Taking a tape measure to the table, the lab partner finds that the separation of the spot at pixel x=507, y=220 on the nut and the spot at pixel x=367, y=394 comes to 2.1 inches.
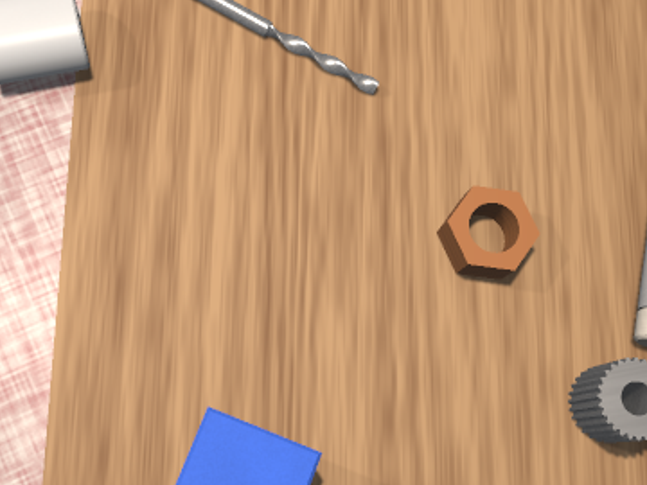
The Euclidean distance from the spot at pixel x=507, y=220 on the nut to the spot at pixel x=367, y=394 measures 2.1 inches.
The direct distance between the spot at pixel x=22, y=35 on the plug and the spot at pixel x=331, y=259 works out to 3.4 inches.
